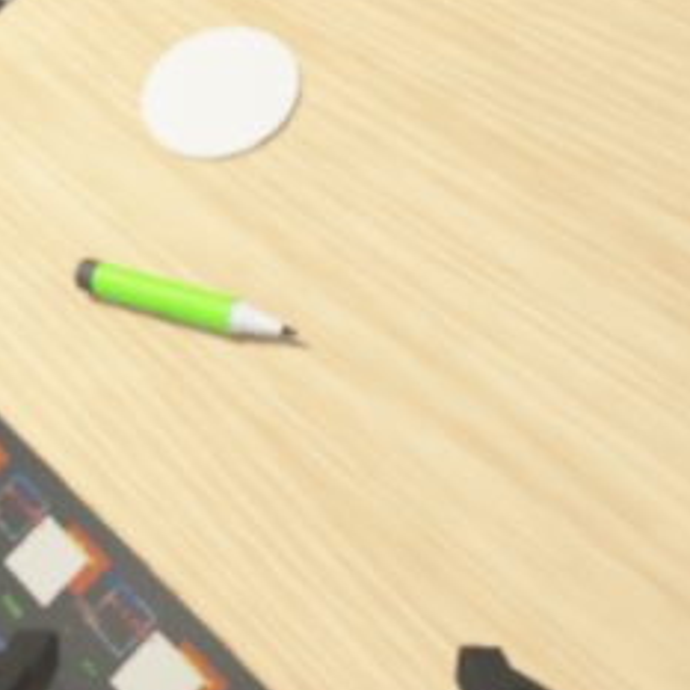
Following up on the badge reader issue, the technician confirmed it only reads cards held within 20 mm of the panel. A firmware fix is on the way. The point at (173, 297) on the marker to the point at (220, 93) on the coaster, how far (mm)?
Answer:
~138 mm
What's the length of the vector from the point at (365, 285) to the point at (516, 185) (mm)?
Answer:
~92 mm
